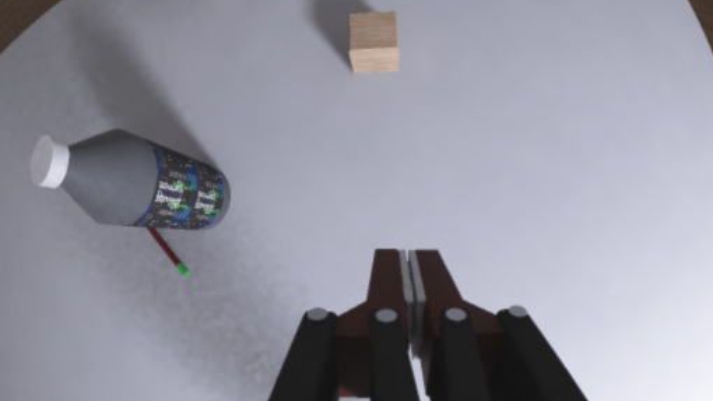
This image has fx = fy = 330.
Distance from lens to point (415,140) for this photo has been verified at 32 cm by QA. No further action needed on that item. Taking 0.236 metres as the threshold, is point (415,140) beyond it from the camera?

yes

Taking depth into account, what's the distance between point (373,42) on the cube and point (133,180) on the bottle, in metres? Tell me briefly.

Between point (373,42) on the cube and point (133,180) on the bottle, the distance is 0.233 metres.

